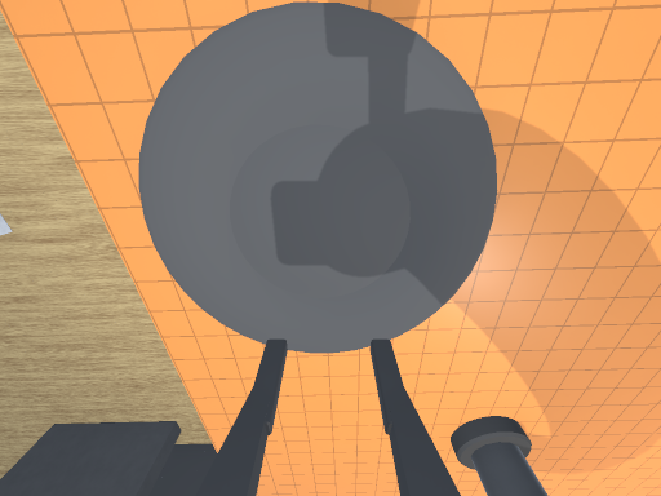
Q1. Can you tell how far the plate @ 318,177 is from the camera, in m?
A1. 0.155

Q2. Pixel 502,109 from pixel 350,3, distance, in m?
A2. 0.108

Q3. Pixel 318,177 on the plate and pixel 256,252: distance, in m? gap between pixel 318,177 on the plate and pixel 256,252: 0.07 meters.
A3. 0.07

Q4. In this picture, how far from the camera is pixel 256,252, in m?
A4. 0.166

